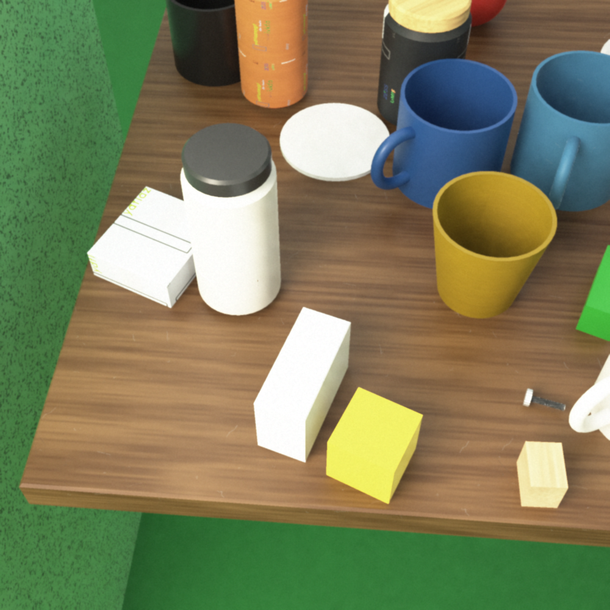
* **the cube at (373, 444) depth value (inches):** 20
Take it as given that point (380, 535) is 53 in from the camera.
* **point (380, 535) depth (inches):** 53
